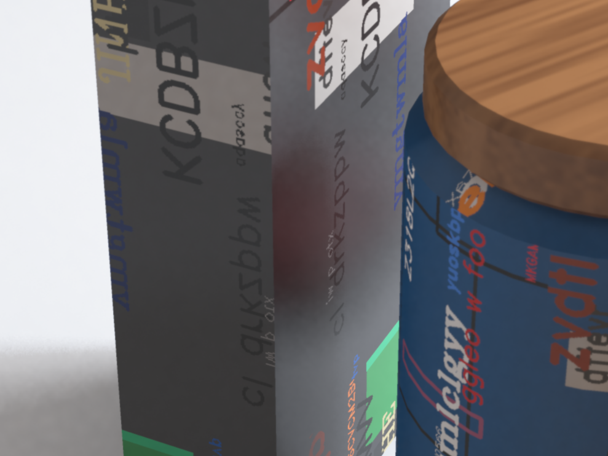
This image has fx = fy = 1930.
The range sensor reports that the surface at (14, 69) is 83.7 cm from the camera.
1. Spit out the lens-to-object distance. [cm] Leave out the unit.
83.7
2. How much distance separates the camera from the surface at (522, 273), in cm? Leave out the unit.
43.4
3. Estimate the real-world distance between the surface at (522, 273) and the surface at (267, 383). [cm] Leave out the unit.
11
